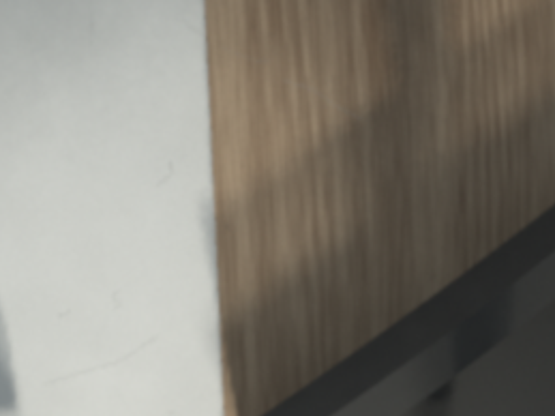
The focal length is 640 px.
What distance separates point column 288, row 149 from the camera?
The distance from the camera to point column 288, row 149 is 4.9in.
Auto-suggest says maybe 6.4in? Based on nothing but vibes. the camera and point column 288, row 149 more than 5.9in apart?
No.
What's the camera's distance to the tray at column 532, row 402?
Relative to the camera, the tray at column 532, row 402 sits at a depth of 5.2in.
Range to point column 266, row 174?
Along the camera's viewing axis, point column 266, row 174 is 4.9in out.
